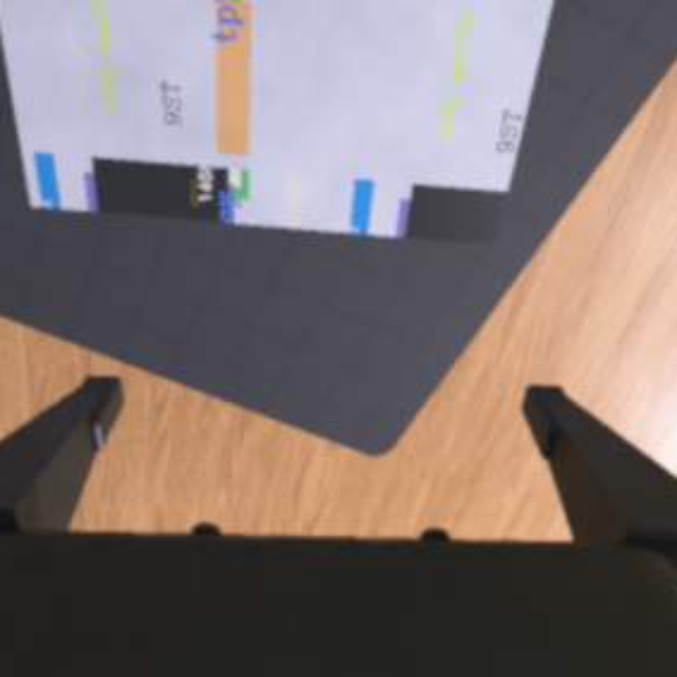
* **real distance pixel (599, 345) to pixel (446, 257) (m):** 0.131
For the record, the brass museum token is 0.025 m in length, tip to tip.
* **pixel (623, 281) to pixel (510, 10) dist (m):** 0.189
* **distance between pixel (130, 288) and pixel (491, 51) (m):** 0.271
